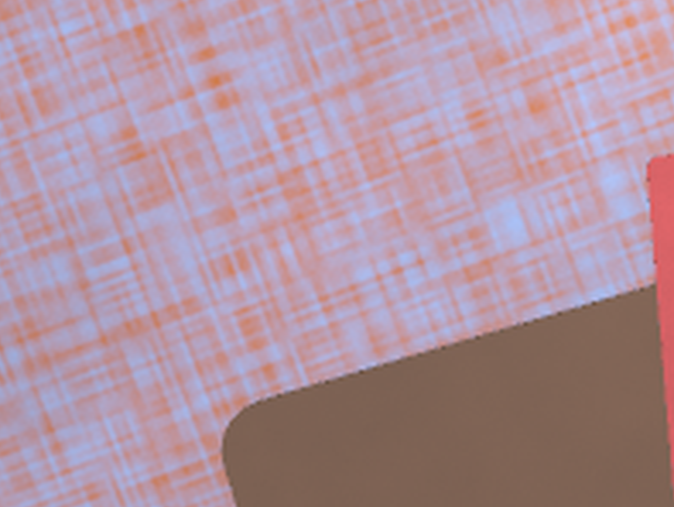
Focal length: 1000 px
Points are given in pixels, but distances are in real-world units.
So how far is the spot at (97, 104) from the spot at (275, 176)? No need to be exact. 5 cm.
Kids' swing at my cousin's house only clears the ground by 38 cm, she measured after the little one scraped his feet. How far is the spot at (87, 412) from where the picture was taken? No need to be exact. 27 cm.
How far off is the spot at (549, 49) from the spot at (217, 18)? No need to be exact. 8 cm.
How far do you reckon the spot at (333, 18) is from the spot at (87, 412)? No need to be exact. 11 cm.
